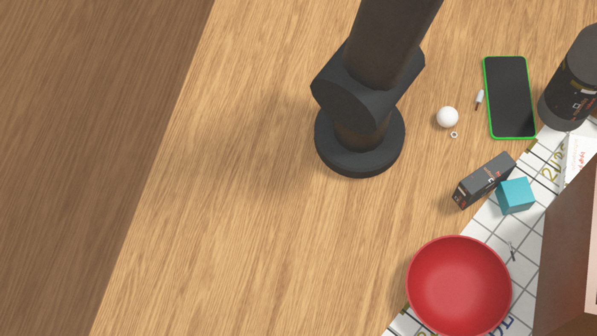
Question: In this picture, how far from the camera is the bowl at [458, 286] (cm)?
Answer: 108.4 centimetres

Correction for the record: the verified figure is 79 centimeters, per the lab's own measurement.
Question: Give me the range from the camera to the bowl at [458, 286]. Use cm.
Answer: 79 centimetres

